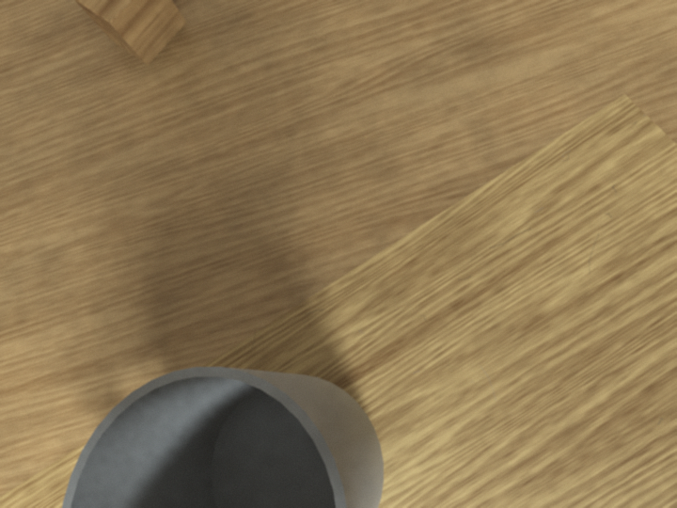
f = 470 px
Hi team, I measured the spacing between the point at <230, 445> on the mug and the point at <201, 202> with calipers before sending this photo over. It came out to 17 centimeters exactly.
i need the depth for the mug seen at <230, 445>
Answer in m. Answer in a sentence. The z-distance from the camera to the mug seen at <230, 445> is 0.292 meters.
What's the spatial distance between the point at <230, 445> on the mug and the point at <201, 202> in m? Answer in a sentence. From the point at <230, 445> on the mug to the point at <201, 202> it is 0.17 meters.
